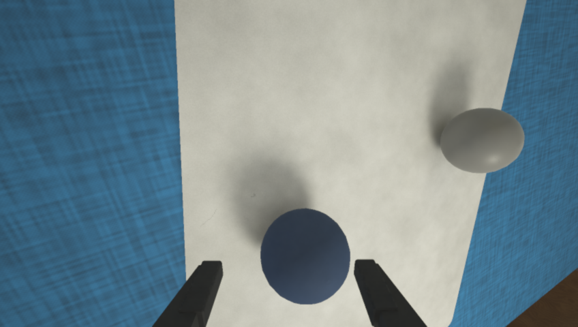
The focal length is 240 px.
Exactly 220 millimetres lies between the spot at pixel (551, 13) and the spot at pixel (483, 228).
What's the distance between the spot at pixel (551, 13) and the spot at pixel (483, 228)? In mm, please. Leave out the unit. 220
